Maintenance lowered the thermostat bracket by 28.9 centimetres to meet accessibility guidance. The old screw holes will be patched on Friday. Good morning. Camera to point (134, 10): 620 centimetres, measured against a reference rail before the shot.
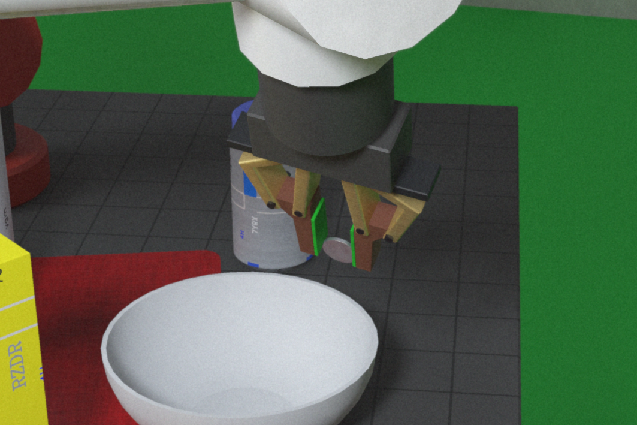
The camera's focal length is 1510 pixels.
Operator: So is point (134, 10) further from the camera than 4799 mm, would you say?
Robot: Yes.
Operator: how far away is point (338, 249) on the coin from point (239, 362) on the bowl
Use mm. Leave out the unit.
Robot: 314
